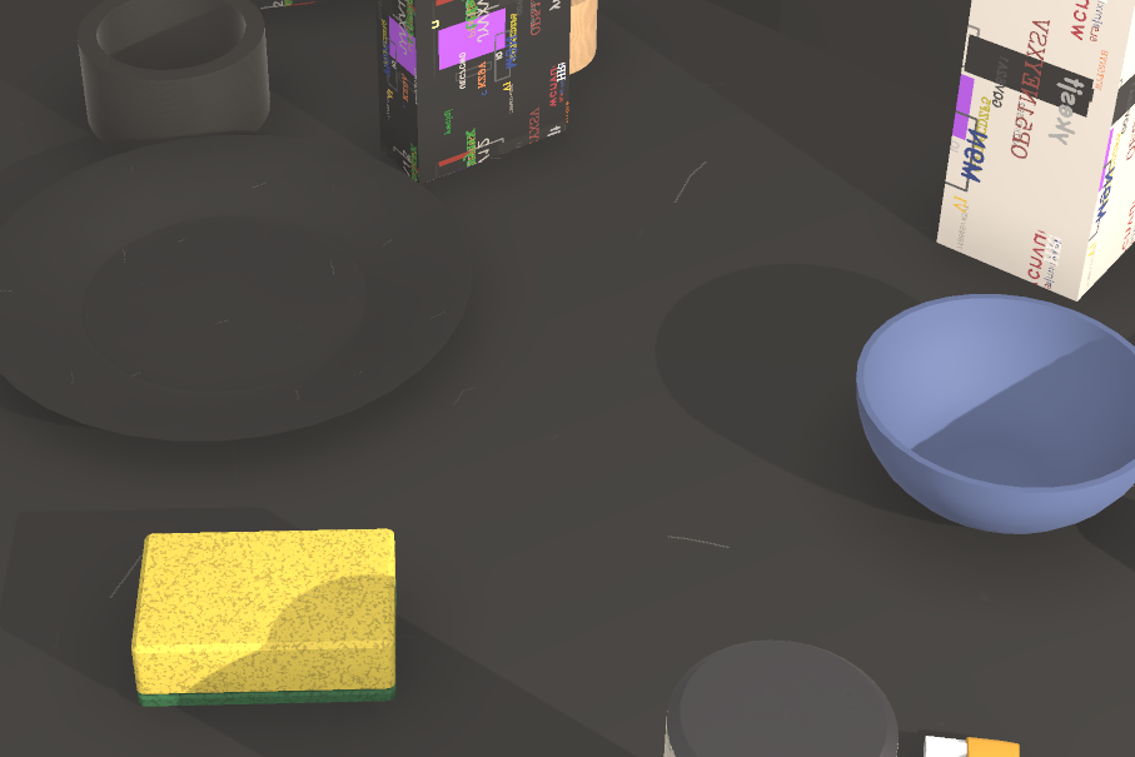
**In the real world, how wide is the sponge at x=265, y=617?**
6.8 cm.

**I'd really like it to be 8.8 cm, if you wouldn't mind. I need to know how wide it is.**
6.8 cm.

